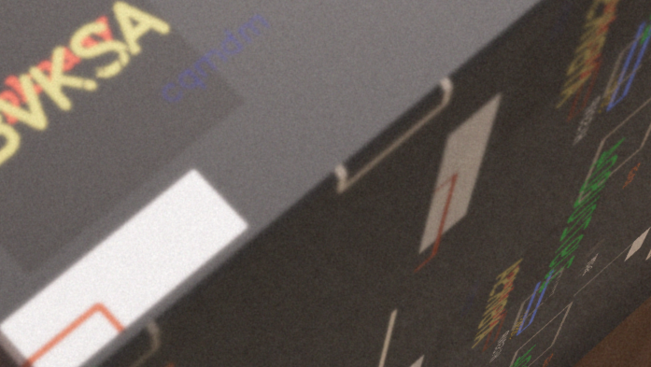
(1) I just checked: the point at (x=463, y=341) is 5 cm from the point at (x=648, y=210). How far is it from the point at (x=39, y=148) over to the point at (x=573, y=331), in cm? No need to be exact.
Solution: In the real scene, the point at (x=39, y=148) and the point at (x=573, y=331) are separated by 21 cm, point to point.
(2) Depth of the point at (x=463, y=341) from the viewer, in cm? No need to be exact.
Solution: The distance from the camera to the point at (x=463, y=341) is 34 cm.
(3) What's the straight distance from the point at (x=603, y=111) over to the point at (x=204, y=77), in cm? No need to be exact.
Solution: In the real scene, the point at (x=603, y=111) and the point at (x=204, y=77) are separated by 8 cm, point to point.
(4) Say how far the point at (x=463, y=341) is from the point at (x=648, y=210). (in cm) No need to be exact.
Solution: Taking depth into account, the point at (x=463, y=341) and the point at (x=648, y=210) are 5 cm apart.
